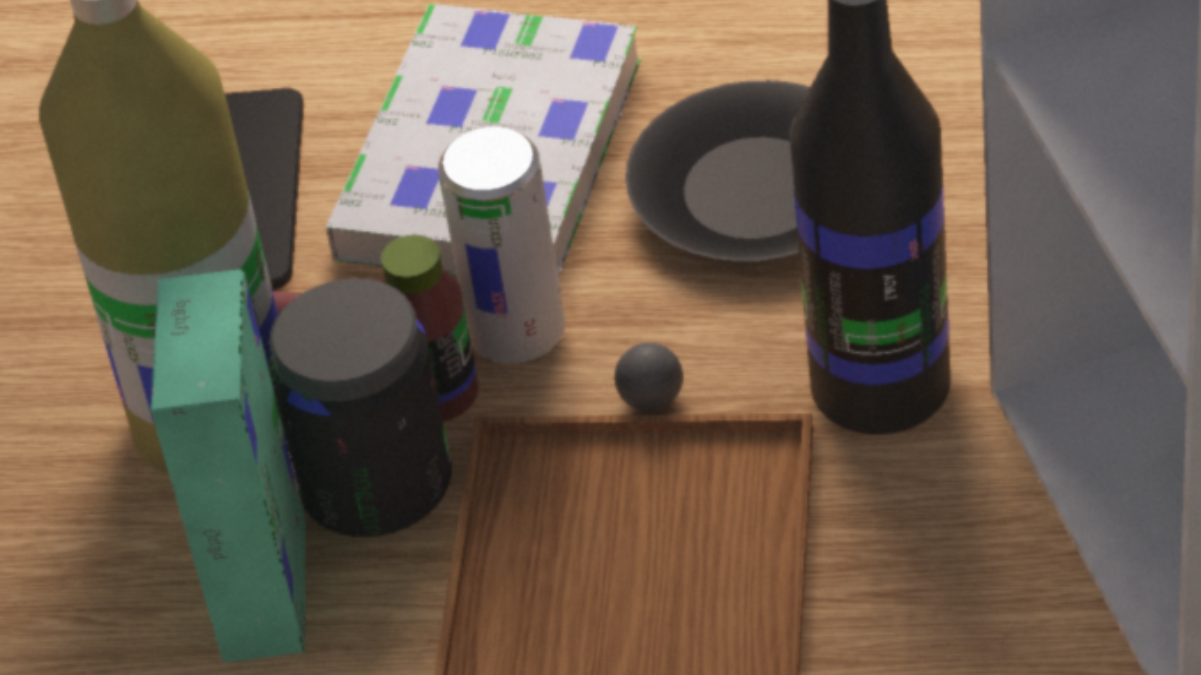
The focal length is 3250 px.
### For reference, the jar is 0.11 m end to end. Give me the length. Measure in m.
0.11 m

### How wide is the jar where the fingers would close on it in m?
0.06 m

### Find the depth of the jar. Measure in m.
1.32 m

